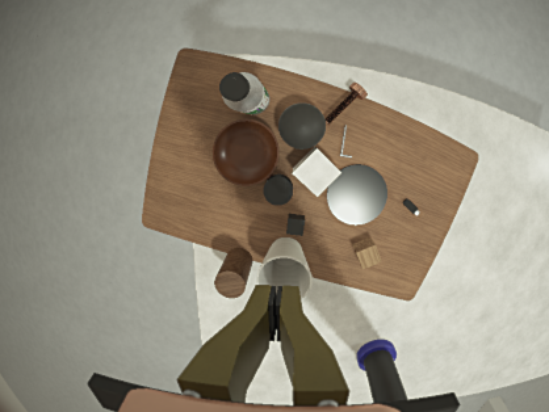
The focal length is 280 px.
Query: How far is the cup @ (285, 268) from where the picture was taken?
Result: It's 475 millimetres away.
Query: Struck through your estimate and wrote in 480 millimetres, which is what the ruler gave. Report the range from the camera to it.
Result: The depth is 480 millimetres.
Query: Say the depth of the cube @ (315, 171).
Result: 393 millimetres from the camera.
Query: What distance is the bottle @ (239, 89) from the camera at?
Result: That's 275 millimetres.
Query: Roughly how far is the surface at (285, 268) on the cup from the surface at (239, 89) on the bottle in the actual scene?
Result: It comes to 311 millimetres.
